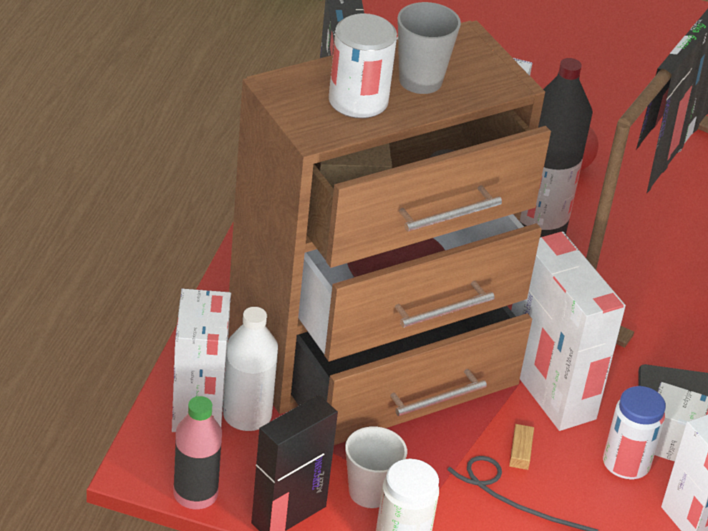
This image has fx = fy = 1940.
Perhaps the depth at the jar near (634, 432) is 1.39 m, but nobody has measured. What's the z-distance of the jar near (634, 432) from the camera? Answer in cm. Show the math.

Real span ≈ 6.1 cm
Edge pixels: (611, 426), (658, 438)
Span in pixels = sqrt((658 - 611)^2 + (438 - 426)^2) = 49 px
Distance from the camera = focal length * real span / span in pixels = 1940 * 6.1 / 49 = 241.5 cm
